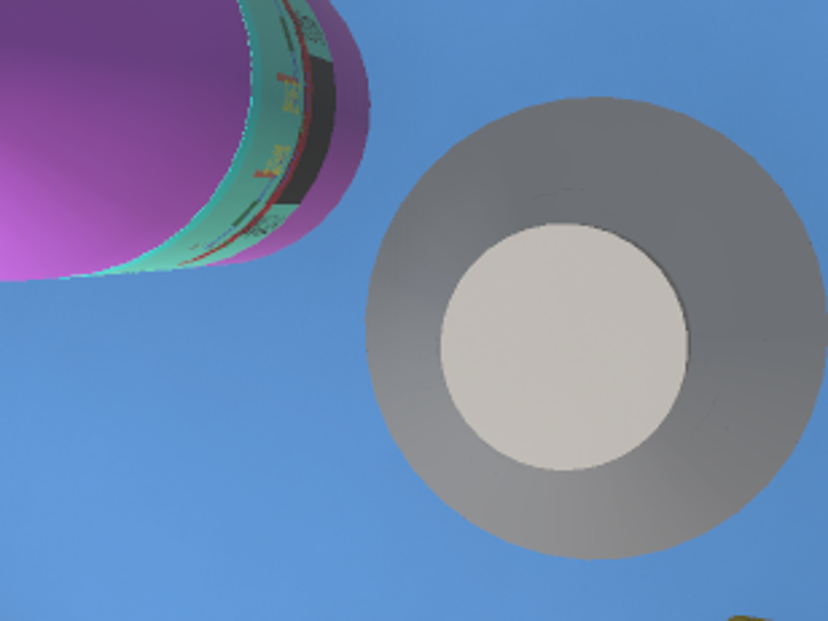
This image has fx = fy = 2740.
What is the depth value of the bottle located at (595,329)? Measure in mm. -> Around 332 millimeters
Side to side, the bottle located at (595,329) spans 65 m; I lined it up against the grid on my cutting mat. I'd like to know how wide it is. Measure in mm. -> That 65 m doesn't fit this picture. I'd estimate 65 millimeters.
